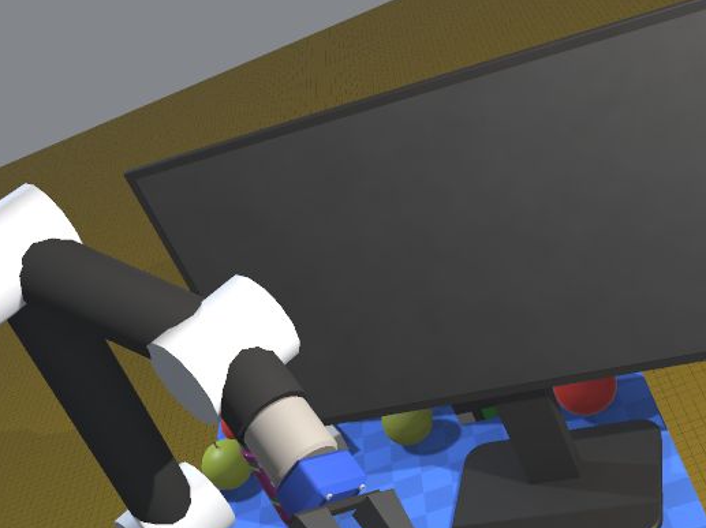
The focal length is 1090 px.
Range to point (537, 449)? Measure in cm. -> 113.4 centimeters.
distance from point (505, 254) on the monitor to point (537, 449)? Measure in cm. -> 25 centimeters.
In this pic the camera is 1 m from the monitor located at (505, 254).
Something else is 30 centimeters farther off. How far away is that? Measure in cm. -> 130 centimeters.
